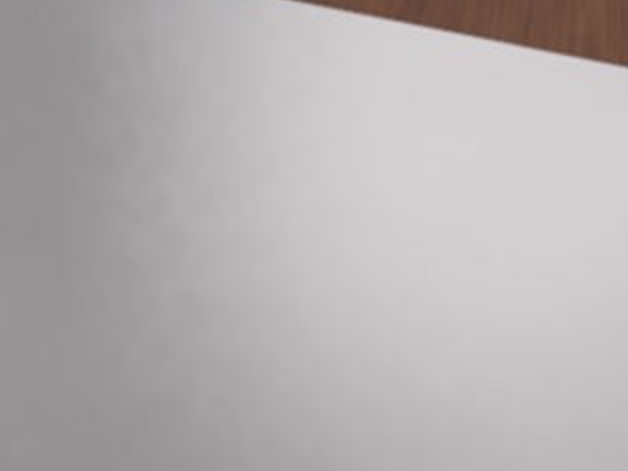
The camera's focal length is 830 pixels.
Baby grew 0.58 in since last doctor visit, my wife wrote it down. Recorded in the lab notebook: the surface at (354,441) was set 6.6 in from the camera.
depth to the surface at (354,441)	6.6 in.
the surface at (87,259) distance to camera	7.4 in.
